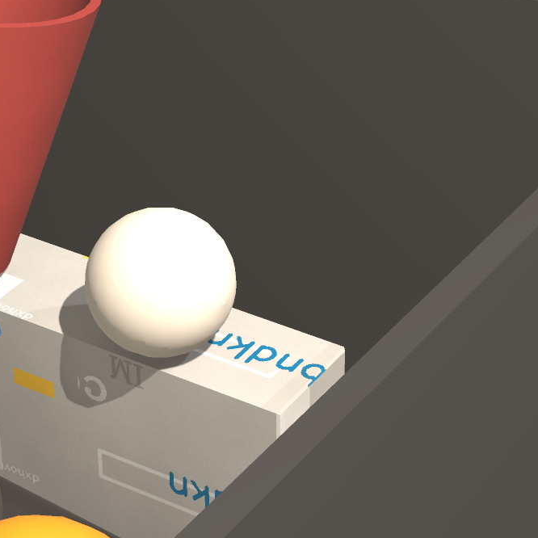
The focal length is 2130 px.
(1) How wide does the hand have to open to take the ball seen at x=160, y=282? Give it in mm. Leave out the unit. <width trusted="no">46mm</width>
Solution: 42
